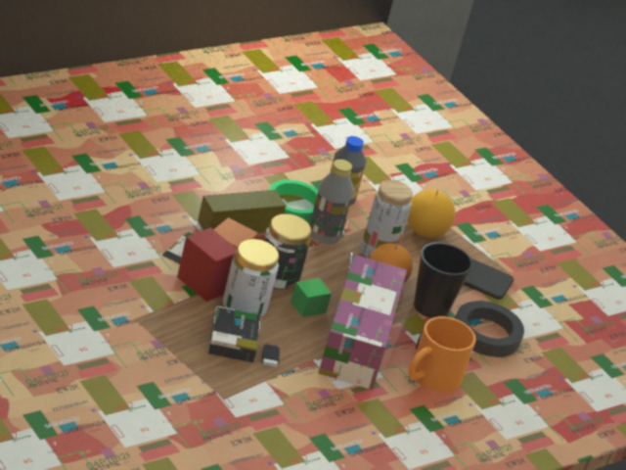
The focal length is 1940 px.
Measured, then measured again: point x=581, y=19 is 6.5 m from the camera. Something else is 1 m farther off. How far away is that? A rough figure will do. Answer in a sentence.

That comes to 7.5 m.

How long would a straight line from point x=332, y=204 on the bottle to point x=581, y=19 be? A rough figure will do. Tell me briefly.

Straight line: 3.2 m.

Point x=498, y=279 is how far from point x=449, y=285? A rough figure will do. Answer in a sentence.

I get 0.2 m.

